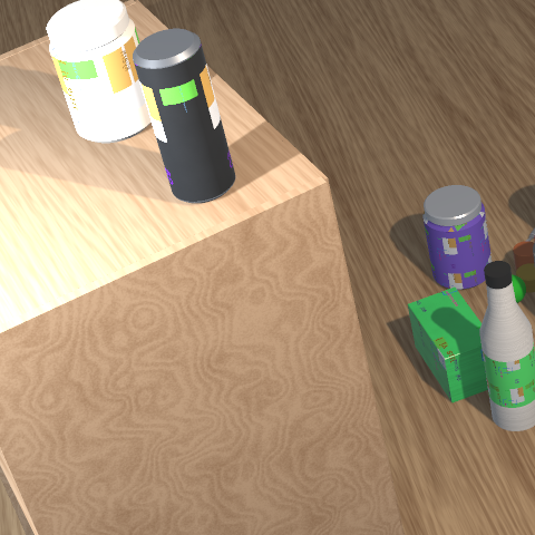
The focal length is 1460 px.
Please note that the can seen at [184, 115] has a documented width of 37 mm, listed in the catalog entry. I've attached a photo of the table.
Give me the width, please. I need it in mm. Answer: 37 mm
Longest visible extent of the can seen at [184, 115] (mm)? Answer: Roughly 101 mm
